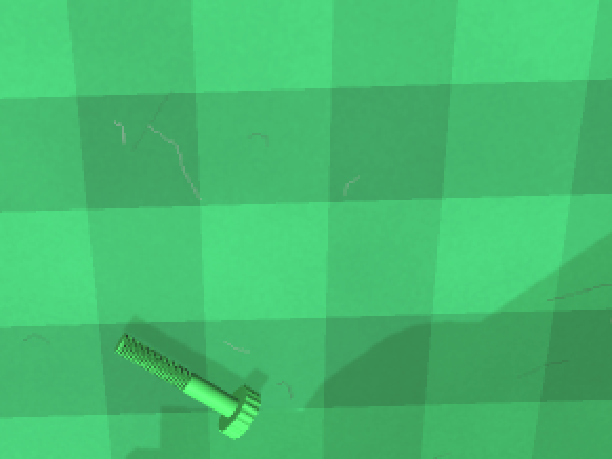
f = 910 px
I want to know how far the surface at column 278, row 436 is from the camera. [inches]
5 inches or so.
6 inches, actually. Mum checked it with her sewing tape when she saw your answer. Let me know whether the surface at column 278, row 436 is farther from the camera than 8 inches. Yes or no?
No.
